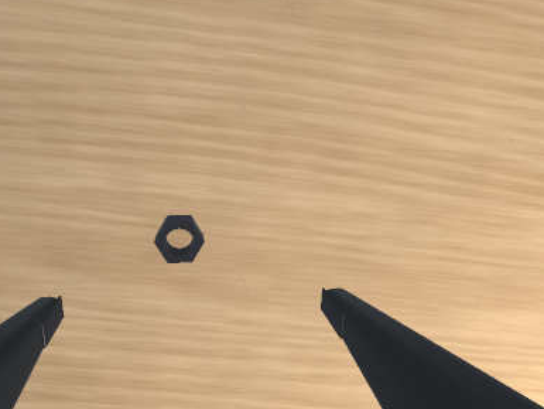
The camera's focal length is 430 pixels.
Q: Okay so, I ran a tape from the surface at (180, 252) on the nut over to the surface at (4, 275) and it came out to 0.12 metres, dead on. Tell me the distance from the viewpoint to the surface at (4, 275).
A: 0.263 metres.
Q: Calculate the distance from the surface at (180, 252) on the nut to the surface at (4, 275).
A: 0.12 metres.
